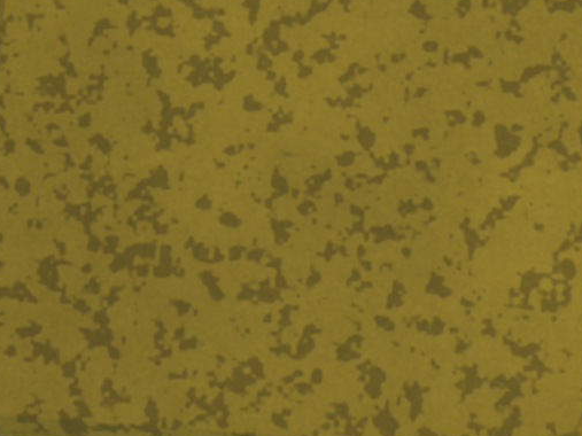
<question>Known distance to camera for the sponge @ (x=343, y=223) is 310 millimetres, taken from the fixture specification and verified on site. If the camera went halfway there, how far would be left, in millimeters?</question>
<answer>155 millimetres.</answer>
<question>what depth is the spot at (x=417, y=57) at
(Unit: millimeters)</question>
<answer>Around 315 millimetres.</answer>
